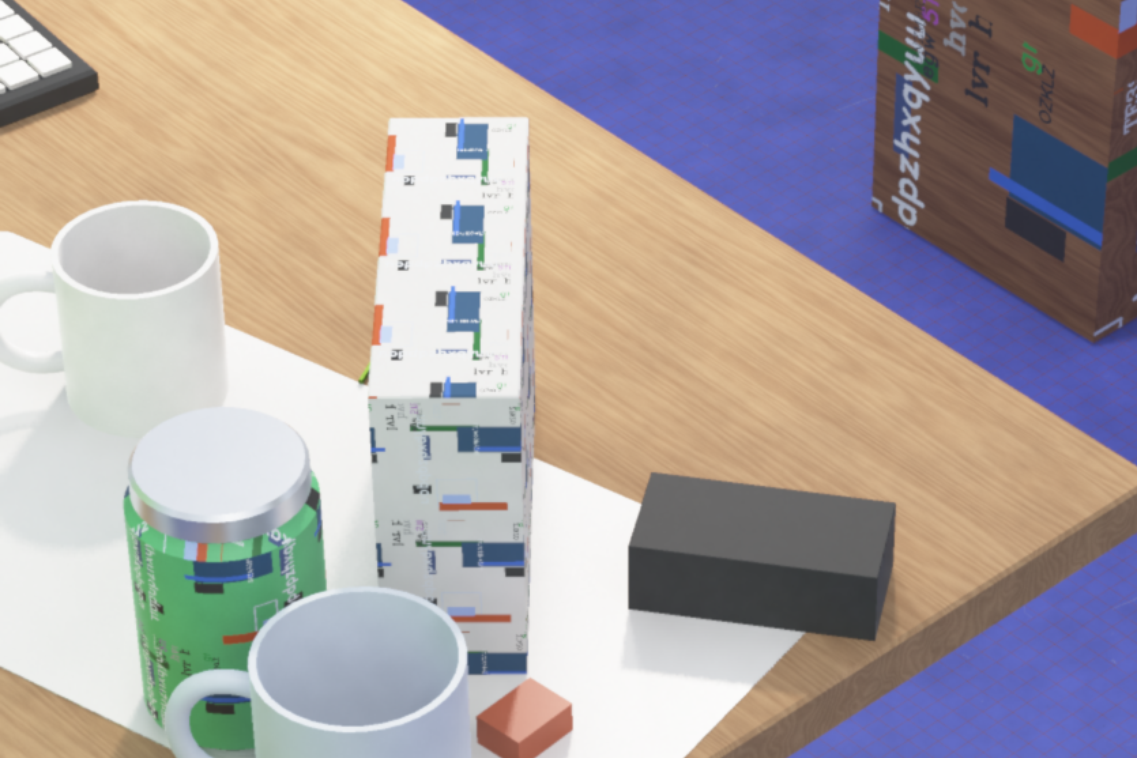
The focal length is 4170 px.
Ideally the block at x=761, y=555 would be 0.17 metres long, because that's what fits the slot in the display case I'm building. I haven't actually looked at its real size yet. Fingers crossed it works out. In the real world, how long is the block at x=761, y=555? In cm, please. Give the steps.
Depth ≈ 180.0 cm
Opposite edges: (629, 539), (891, 572)
Span in pixels = √((891 - 629)² + (572 - 539)²) = 264 px
True span = depth · span in pixels / focal length = 180.0 · 264 / 4170 = 11.4 cm
